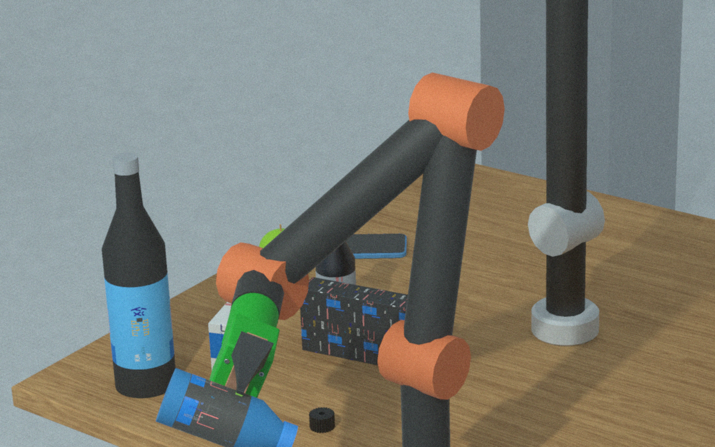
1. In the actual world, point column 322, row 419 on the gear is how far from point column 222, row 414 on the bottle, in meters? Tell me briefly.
roughly 0.5 m
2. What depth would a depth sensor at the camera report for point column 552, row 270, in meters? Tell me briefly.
Roughly 2.3 m.
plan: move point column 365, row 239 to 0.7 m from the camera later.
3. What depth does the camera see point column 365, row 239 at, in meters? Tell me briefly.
2.6 m.
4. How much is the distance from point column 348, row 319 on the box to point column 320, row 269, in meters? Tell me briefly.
It comes to 0.1 m.
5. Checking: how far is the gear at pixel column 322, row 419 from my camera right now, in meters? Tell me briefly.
Somewhere near 2.1 m.
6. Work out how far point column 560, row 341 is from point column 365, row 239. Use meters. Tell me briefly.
roughly 0.4 m
